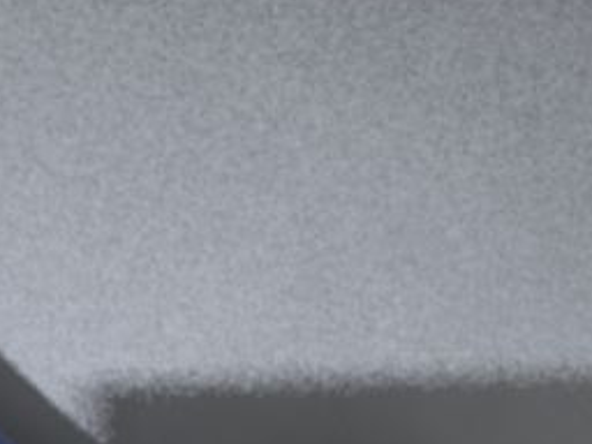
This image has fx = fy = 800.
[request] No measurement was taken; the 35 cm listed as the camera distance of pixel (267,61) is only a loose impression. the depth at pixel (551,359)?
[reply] 10.7 cm or so.
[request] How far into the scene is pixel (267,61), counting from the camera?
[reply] I'd say 8.9 cm.
